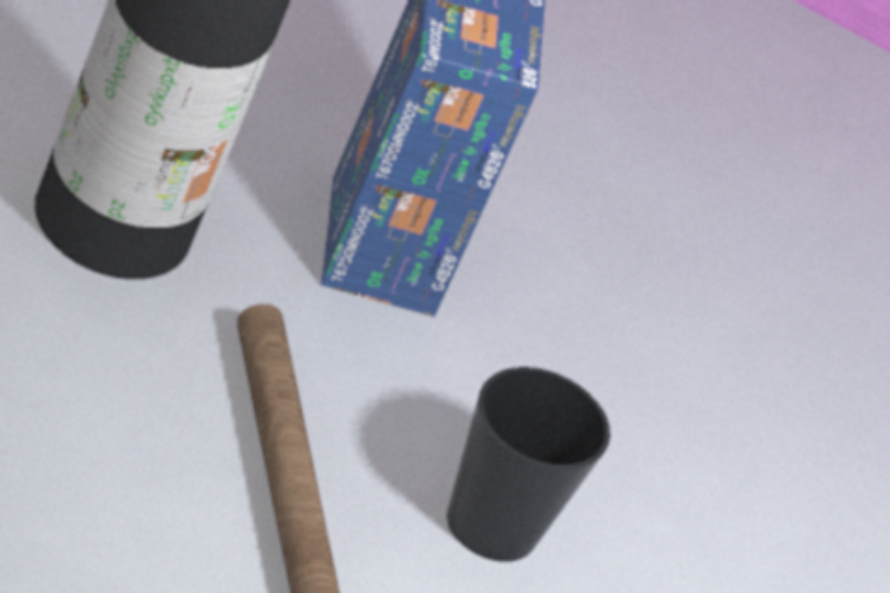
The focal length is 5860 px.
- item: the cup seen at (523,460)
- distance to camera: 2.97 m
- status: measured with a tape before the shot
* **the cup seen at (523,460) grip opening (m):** 0.06
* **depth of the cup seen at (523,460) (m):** 2.97
